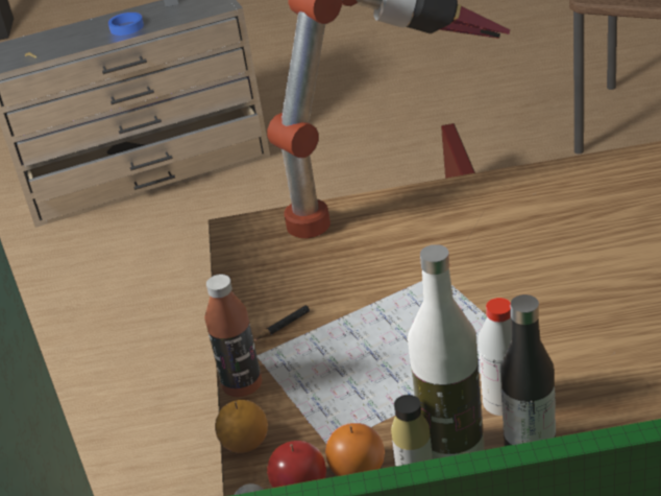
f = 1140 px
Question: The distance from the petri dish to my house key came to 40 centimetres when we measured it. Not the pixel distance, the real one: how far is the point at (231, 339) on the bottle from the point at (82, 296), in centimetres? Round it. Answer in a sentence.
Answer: The vector from the point at (231, 339) on the bottle to the point at (82, 296) has a length of 163 centimetres.

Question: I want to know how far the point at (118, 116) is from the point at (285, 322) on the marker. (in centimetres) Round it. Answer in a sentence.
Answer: Measured in 3D, the distance from the point at (285, 322) on the marker to the point at (118, 116) is 173 centimetres.

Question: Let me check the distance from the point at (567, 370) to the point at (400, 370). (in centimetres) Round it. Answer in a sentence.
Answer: The direct distance between the point at (567, 370) and the point at (400, 370) works out to 21 centimetres.

